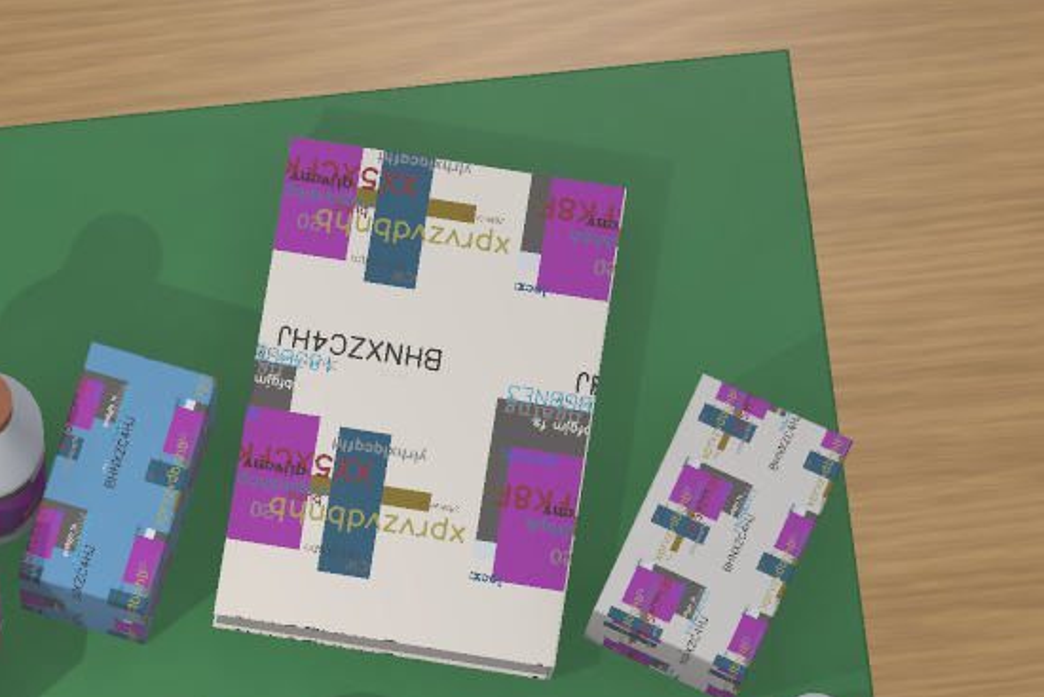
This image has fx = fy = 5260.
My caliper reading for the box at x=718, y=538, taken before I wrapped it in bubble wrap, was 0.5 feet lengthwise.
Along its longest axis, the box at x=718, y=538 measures 0.5 feet.
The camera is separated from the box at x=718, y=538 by 9.1 feet.
